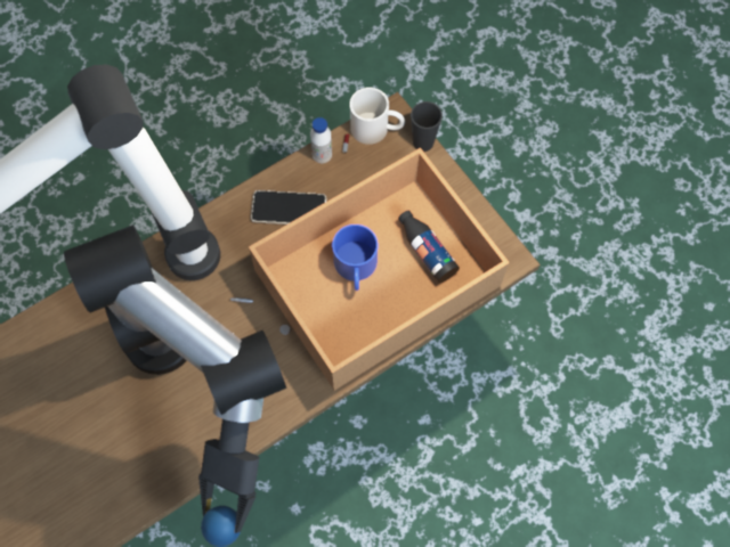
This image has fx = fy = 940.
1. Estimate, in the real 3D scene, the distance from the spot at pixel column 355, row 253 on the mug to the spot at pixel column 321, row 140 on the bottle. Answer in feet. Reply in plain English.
Estimated: 0.8 ft.
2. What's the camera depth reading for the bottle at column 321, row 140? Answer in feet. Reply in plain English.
Depth: 6.3 ft.
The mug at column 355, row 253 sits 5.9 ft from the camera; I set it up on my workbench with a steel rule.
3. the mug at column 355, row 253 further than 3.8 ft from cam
Yep
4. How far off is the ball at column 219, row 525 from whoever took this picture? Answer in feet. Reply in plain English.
The camera is 4.7 ft from the ball at column 219, row 525.
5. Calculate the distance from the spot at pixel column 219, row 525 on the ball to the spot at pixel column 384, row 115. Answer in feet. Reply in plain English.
Straight line: 2.8 ft.
